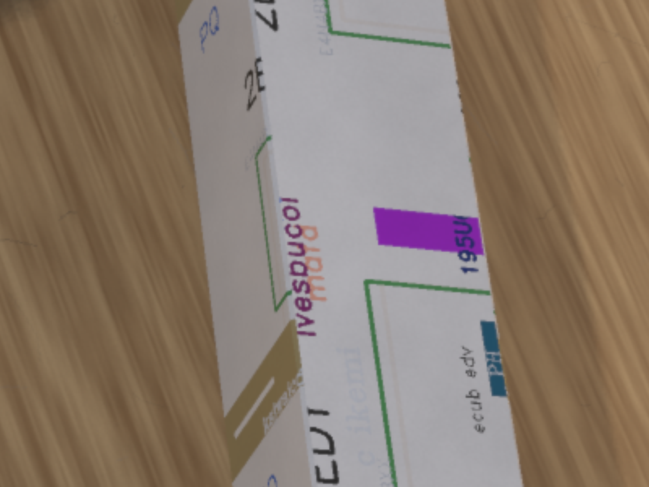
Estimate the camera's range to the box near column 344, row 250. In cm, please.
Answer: 79.9
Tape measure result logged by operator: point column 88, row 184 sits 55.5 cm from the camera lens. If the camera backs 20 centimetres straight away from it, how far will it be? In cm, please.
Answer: 75.5
